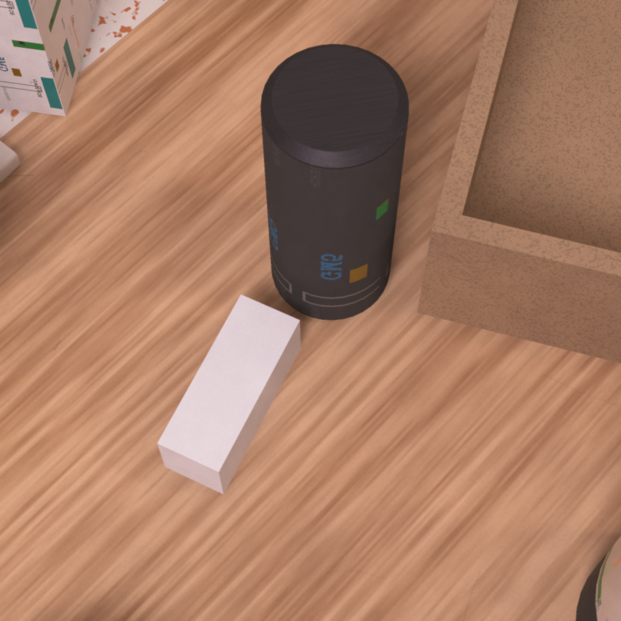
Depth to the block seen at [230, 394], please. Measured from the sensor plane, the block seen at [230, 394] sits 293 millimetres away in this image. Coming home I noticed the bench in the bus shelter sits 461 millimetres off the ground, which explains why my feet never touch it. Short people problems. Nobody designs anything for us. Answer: The camera is 293 millimetres from the block seen at [230, 394].
